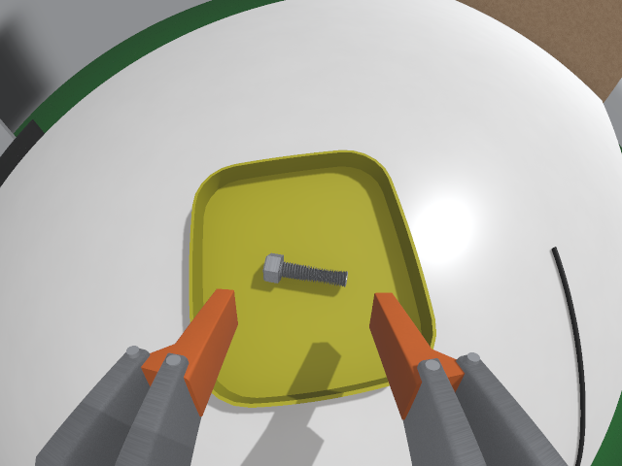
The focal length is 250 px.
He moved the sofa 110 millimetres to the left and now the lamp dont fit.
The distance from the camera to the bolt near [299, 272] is 146 millimetres.
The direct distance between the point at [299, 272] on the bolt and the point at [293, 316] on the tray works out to 27 millimetres.
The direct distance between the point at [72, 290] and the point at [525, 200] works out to 428 millimetres.
